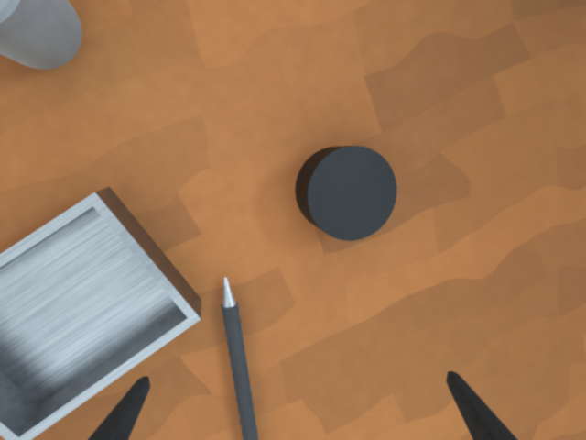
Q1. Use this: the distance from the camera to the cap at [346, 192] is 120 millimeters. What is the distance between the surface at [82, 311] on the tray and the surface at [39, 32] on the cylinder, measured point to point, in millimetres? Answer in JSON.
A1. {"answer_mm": 85}

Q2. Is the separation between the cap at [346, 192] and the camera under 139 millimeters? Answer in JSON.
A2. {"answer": true}

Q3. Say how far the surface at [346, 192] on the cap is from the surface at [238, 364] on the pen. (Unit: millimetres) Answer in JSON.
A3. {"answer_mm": 76}

